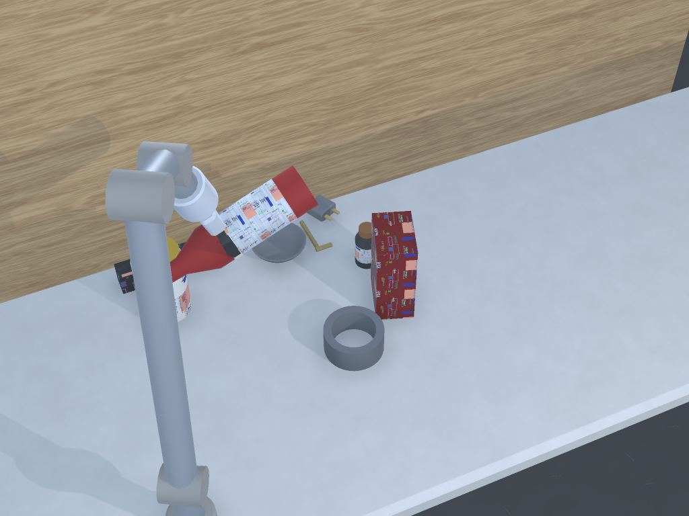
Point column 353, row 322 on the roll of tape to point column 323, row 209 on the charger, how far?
approximately 0.28 meters
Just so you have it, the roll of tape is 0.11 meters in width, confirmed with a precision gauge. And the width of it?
0.11 meters
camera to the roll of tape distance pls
approximately 1.96 meters
